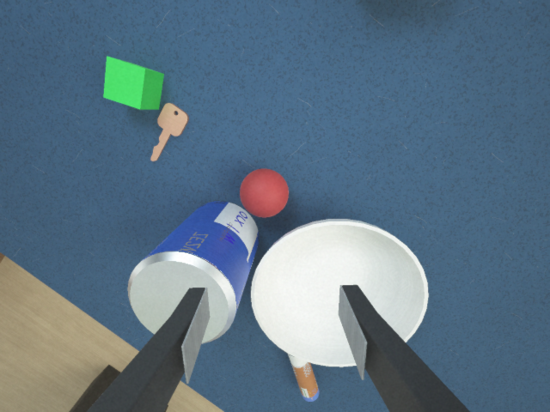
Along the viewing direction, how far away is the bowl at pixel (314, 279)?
28.5 centimetres.
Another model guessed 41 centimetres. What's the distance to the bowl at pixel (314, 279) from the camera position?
28.5 centimetres.
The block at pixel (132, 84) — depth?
21.3 centimetres.
